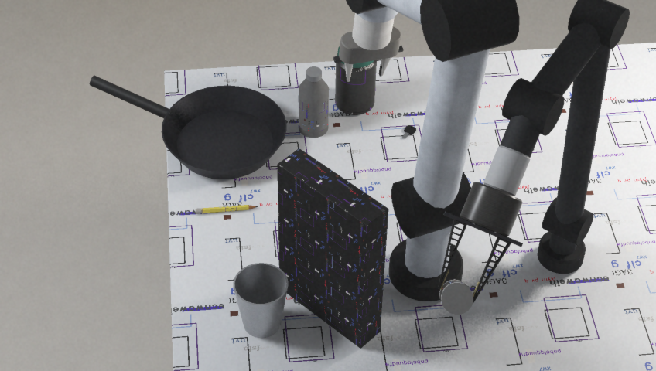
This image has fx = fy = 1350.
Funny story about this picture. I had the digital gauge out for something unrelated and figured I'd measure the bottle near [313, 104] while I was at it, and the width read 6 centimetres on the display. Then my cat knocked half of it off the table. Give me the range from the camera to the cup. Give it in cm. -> About 246 centimetres.
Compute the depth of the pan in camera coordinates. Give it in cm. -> About 282 centimetres.
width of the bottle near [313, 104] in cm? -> 6 centimetres.
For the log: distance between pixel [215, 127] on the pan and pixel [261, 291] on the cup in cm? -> About 49 centimetres.
